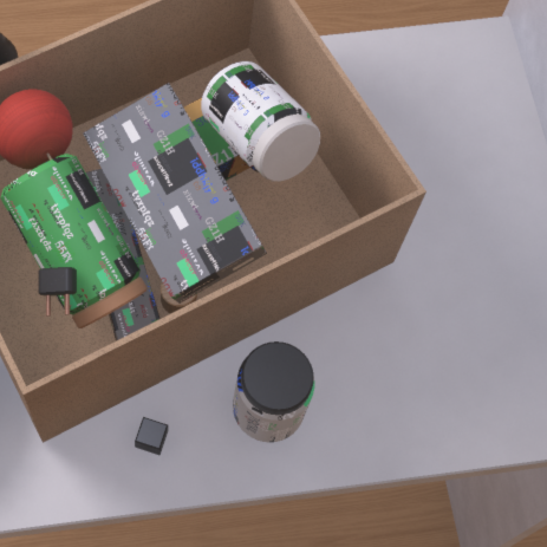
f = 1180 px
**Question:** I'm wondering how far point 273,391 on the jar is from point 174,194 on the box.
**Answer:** 20.6 cm

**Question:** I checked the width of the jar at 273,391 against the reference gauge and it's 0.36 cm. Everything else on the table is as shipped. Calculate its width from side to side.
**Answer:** I think there's been a mix-up: it looks like 6.7 cm, not 0.36 cm.

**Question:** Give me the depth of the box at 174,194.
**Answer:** 110.8 cm

